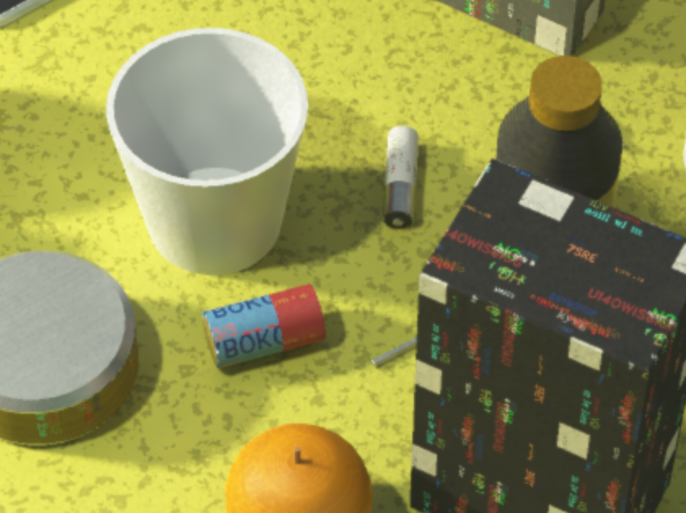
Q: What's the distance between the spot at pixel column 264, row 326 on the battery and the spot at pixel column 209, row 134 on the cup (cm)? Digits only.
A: 10.9
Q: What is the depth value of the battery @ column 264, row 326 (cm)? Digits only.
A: 118.7
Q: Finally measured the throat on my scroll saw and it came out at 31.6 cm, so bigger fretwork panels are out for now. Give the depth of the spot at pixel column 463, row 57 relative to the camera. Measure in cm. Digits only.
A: 130.6
